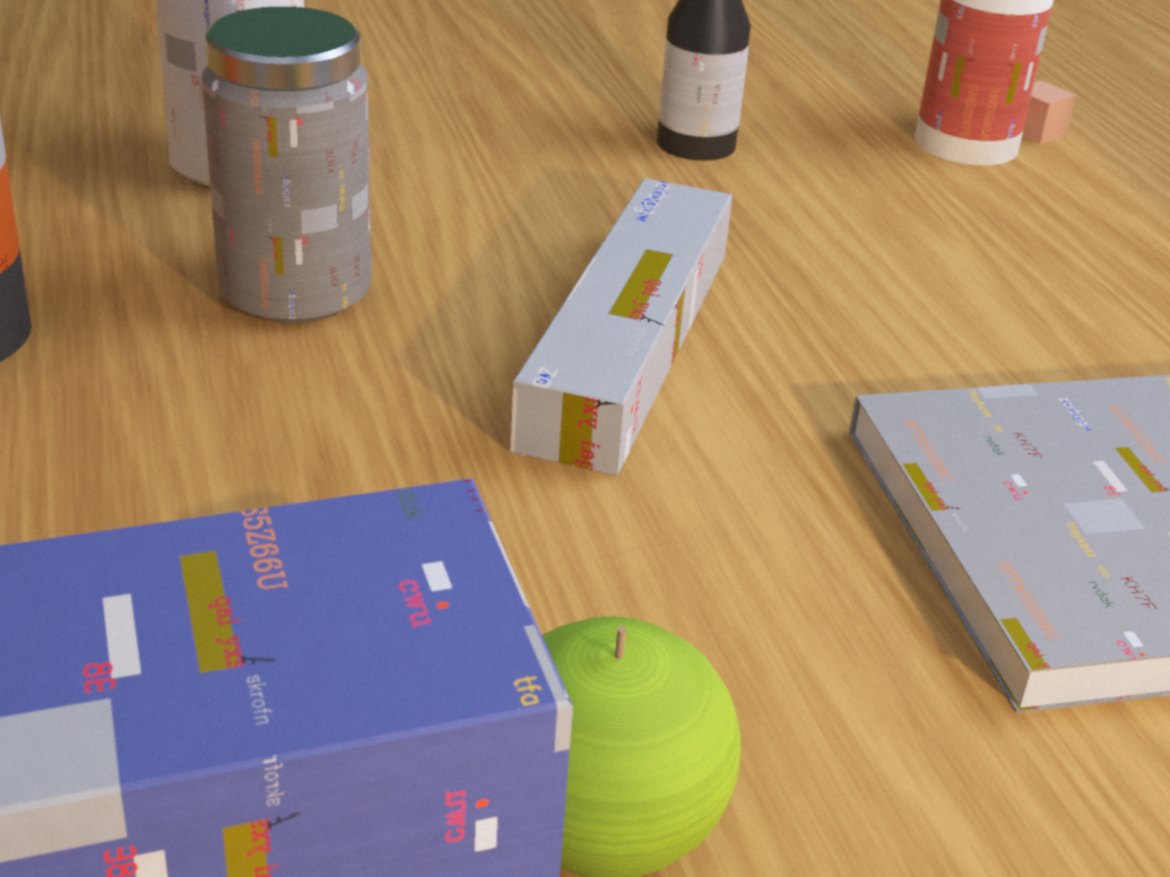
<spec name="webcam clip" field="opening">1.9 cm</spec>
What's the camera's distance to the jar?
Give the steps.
Real size ≈ 13.9 cm
Opposite edges: (284, 6), (289, 322)
Apparent size = √((289 − 284)² + (322 − 6)²) = 316 px
Focal length ≈ 1570 px
Depth = focal length × real size ÷ apparent size = 1570 × 13.9 ÷ 316 = 69.1 cm
